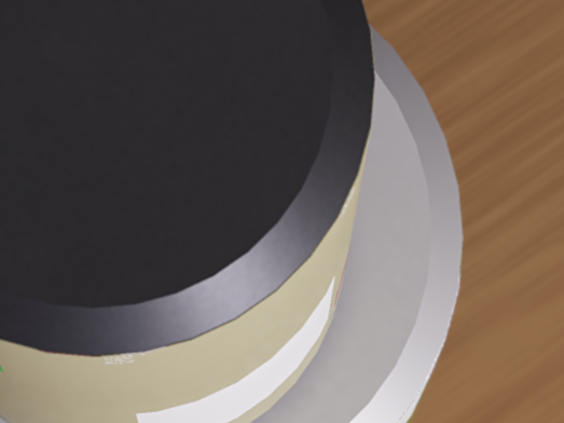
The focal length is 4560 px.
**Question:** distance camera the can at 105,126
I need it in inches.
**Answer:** The depth is 16.9 in.

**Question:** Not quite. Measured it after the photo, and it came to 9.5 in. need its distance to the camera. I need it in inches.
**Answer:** The depth is 9.5 in.

